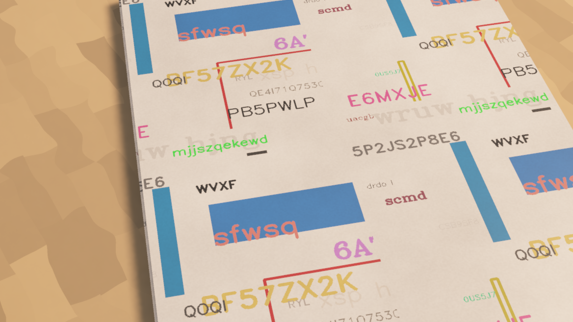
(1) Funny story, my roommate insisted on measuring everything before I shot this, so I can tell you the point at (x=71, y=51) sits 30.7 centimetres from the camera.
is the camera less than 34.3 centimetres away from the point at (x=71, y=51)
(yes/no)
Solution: yes
